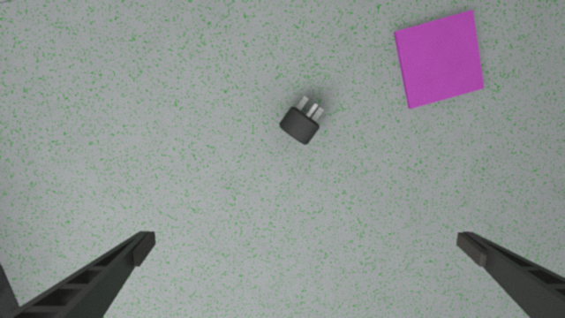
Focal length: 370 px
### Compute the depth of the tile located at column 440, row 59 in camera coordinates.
around 42.7 cm

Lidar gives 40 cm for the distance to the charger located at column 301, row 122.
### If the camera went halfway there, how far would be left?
20 cm

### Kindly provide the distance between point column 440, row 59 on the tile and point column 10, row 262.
around 58.1 cm

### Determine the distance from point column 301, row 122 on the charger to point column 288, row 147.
around 5.6 cm

